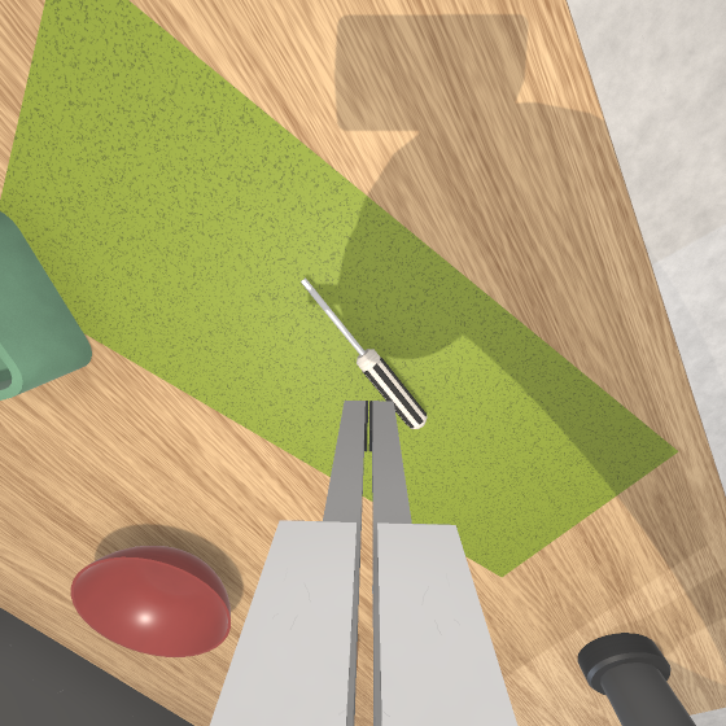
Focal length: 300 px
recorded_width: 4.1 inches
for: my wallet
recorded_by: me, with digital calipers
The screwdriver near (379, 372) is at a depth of 9 inches.
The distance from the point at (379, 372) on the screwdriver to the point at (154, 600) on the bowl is 15 inches.
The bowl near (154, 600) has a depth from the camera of 14 inches.
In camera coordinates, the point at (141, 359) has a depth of 9 inches.
